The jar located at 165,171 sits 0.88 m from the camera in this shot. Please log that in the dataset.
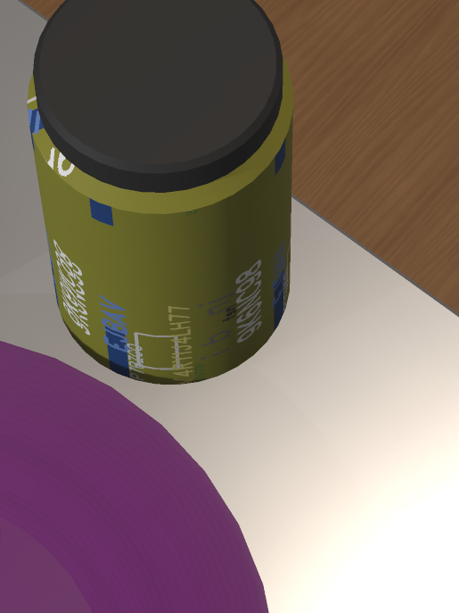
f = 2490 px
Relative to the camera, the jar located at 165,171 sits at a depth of 0.88 m.
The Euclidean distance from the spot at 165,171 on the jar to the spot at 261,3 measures 1.271 m.
